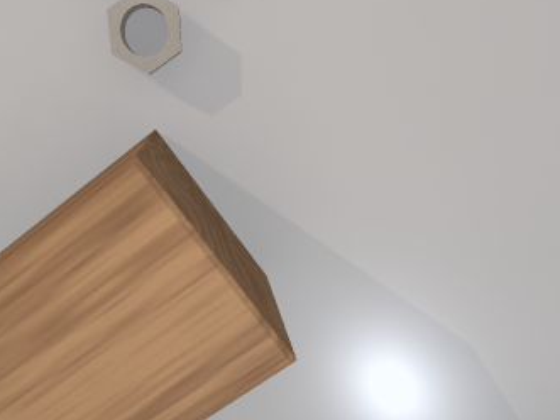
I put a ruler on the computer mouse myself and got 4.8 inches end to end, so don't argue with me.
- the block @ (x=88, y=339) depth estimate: 3.9 inches
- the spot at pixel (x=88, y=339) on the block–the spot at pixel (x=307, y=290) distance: 2.9 inches
